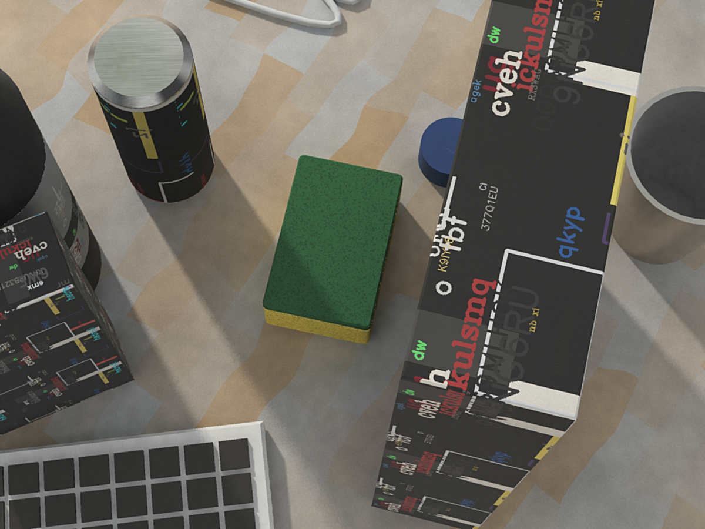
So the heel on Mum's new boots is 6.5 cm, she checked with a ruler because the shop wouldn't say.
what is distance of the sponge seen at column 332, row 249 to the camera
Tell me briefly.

The camera sees the sponge seen at column 332, row 249 at a depth of 68.5 cm.

